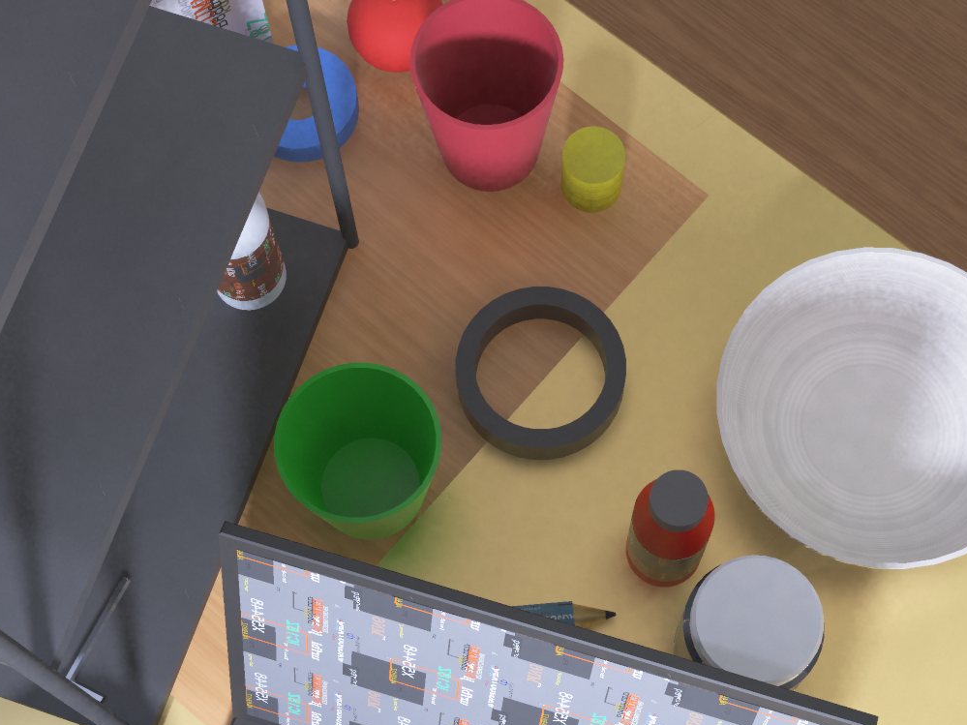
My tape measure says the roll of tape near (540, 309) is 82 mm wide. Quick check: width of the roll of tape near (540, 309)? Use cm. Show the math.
True size = 8.2 cm (as stated)
No estimate is needed, so the answer is 8.2 cm.
